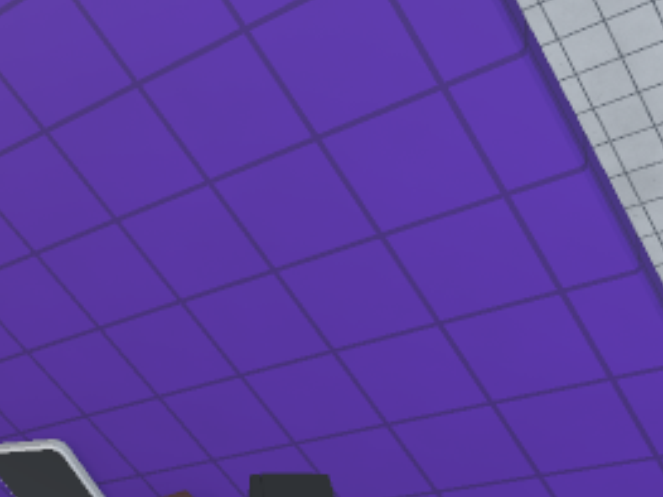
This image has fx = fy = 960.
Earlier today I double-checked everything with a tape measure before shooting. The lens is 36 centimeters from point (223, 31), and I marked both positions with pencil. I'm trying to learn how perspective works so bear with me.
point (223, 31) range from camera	36 centimeters
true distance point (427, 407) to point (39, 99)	23.1 centimeters
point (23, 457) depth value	55.3 centimeters
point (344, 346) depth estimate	45.7 centimeters
